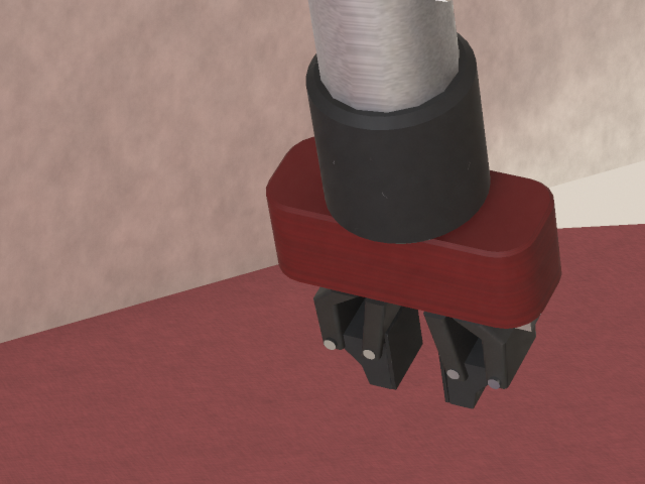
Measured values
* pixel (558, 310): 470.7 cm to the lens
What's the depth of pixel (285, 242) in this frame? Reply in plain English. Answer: It's 96.6 cm away.
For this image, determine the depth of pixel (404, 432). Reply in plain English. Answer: The camera is 419 cm from pixel (404, 432).
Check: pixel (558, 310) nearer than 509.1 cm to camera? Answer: Yes
